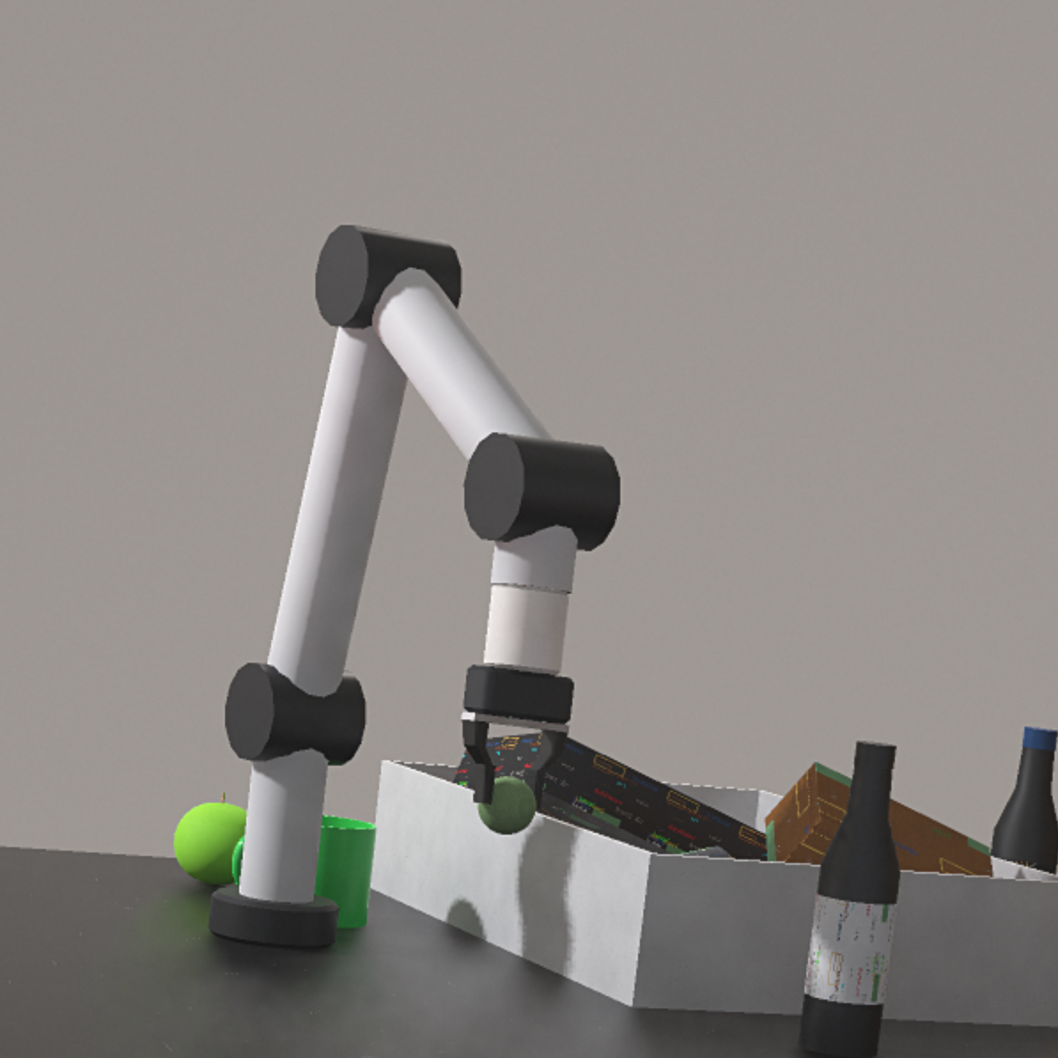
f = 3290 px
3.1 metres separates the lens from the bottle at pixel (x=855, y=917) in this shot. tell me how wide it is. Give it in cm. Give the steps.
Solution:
Depth ≈ 310.0 cm (from the question)
Endpoints: (818, 894), (895, 904)
Size in pixels = √((895 - 818)² + (904 - 894)²) = 78 px
Physical size = depth · size in pixels / focal length = 310.0 · 78 / 3290 = 7.3 cm
